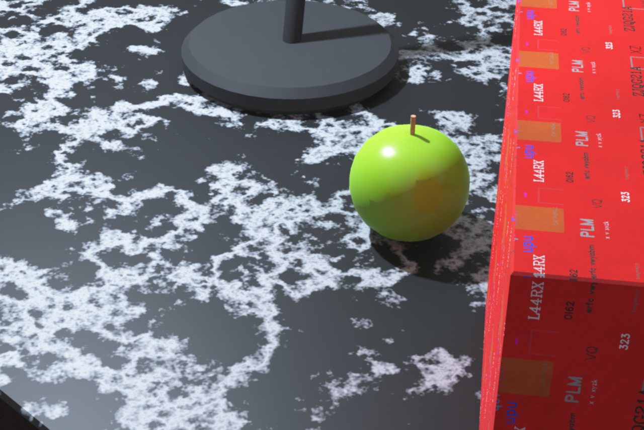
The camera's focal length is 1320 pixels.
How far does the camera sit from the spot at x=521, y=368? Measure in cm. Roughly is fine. 38 centimetres
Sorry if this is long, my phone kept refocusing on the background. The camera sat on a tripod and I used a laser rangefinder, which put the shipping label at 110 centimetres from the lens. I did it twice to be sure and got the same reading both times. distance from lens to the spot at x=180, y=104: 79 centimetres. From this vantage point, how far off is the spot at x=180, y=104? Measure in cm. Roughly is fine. 79 centimetres
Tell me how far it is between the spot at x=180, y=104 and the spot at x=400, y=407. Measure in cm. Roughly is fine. 30 centimetres
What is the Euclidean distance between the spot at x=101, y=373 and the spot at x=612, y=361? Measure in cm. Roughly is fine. 28 centimetres
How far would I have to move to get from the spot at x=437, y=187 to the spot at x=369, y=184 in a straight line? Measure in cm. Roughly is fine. 3 centimetres
